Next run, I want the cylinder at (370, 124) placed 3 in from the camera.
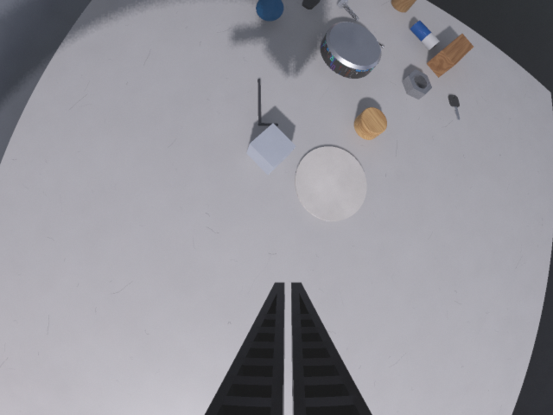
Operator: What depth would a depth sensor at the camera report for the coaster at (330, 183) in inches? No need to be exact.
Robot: 16 in
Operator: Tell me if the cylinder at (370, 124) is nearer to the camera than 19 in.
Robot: yes
